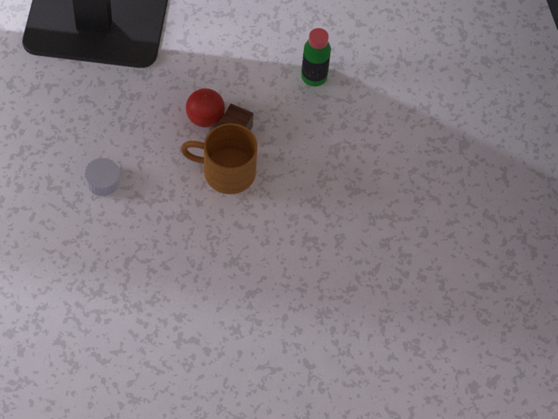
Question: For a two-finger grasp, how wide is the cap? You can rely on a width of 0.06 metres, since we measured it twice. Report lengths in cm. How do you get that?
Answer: Real size = 6.0 cm (from the question)
No estimate is needed, so the answer is 6.0 cm.
